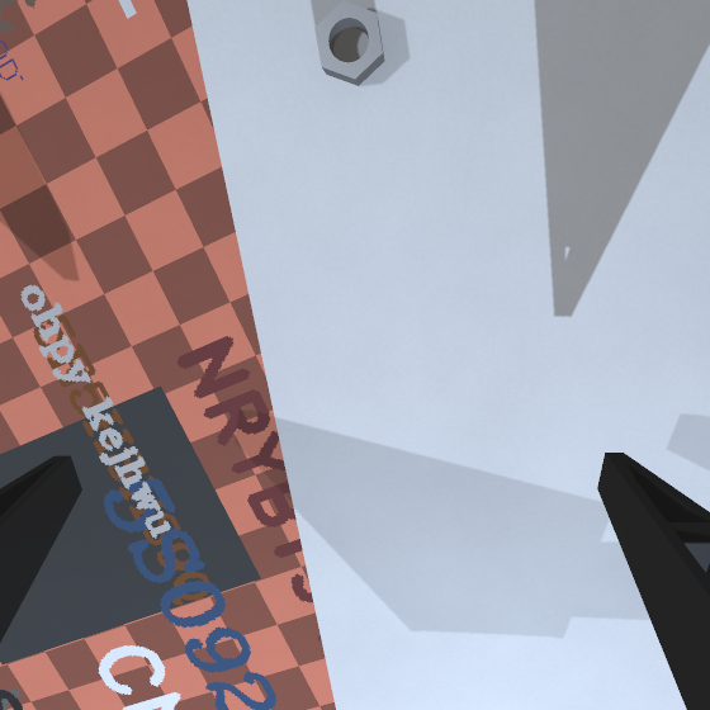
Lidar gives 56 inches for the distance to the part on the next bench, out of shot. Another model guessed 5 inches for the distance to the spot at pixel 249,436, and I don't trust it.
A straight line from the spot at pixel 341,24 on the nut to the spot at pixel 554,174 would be 2 inches long.
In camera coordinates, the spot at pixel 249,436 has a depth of 6 inches.
